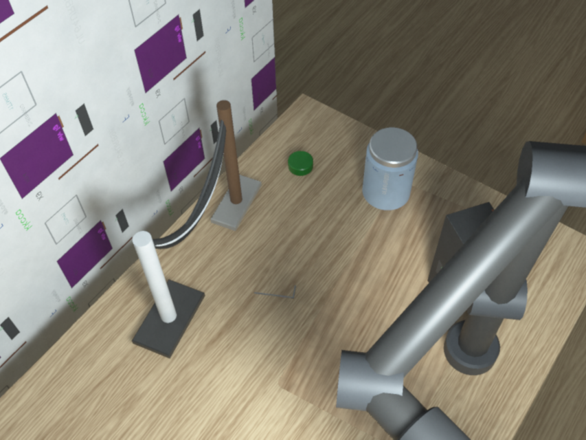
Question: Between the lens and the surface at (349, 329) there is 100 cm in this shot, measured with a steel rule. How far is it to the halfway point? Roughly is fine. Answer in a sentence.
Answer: Going by the figure you gave, it's 50 cm.

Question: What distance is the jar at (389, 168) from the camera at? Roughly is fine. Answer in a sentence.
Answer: The camera is 103 cm from the jar at (389, 168).

